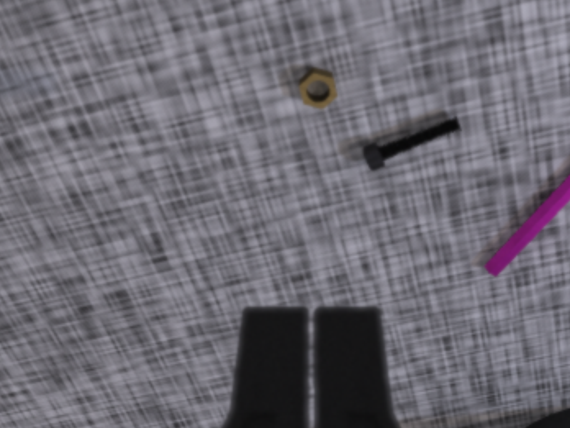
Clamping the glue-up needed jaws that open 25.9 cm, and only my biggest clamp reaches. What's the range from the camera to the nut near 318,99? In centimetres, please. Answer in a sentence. The nut near 318,99 sits 20.5 cm from the camera.
